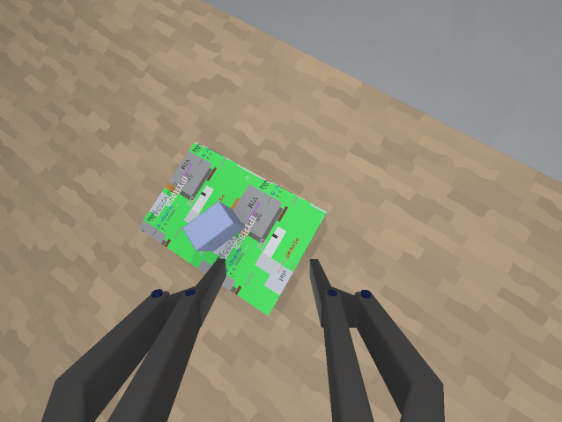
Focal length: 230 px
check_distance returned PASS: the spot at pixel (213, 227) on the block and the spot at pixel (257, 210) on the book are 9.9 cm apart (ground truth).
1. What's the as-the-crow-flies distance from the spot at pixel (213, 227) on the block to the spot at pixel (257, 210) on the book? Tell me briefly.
According to the information above, 9.9 cm.
